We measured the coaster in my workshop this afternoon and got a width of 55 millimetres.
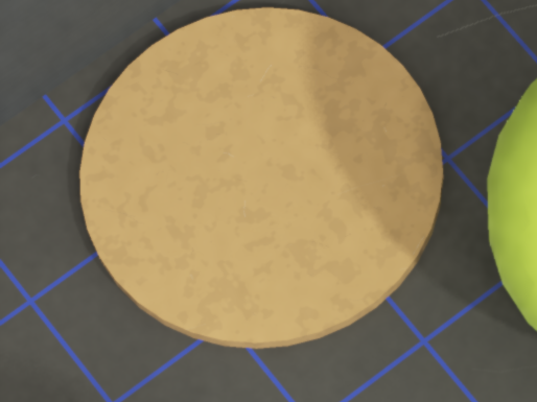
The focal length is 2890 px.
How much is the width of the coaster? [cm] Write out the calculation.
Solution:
Actual size: about 5.5 cm (given)
There's nothing to calculate: the width is 5.5 cm.
